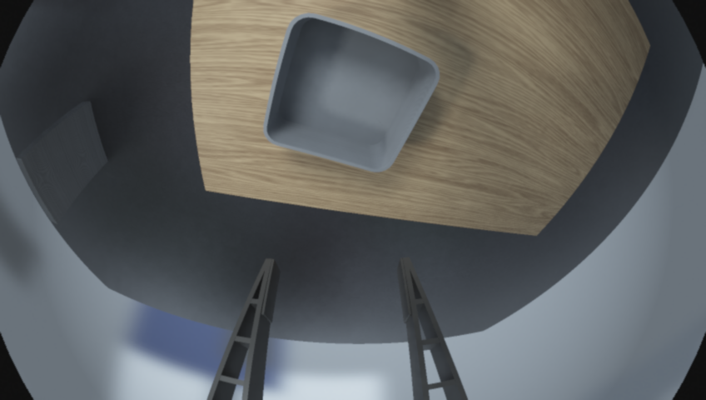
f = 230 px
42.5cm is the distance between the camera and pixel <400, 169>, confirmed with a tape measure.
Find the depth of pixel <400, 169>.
42.5cm
